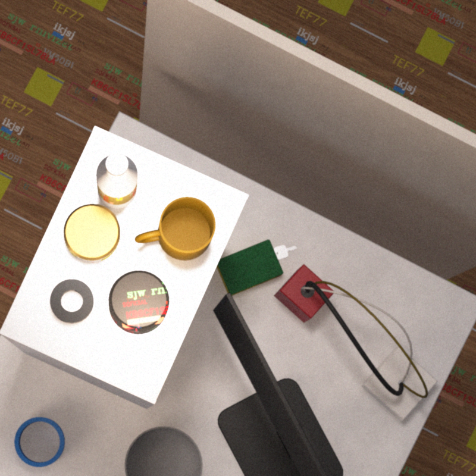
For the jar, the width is 0.09 meters.
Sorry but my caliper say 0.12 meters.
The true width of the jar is 0.12 meters.
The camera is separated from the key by 4.24 meters.
